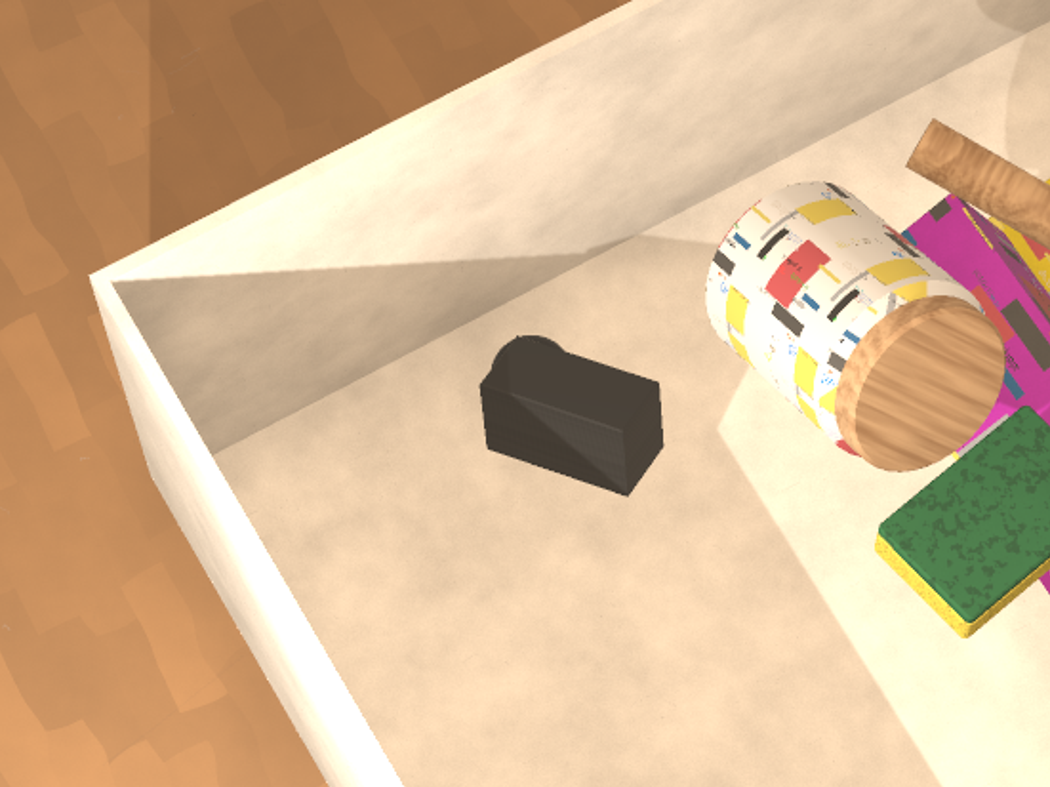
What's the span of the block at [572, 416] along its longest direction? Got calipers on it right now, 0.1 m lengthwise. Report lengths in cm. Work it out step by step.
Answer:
Actual span ≈ 10.0 cm, as given
There's nothing to calculate: the length is 10.0 cm.
